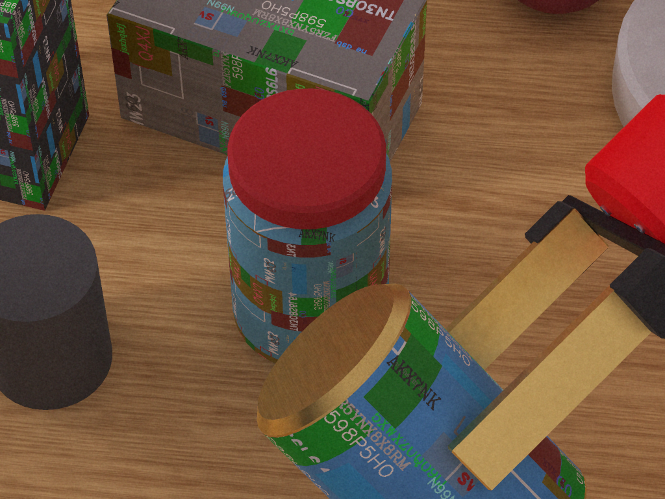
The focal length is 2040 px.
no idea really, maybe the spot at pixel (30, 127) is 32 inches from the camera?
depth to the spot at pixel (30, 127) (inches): 36.3
